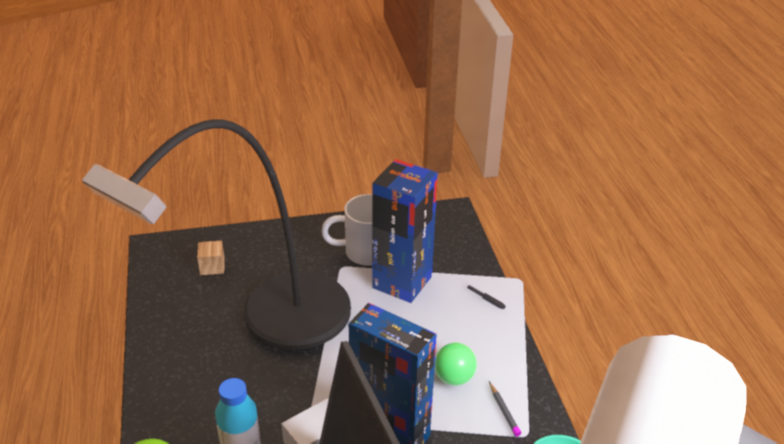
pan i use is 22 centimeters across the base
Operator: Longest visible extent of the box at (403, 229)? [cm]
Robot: Around 20.8 cm long.
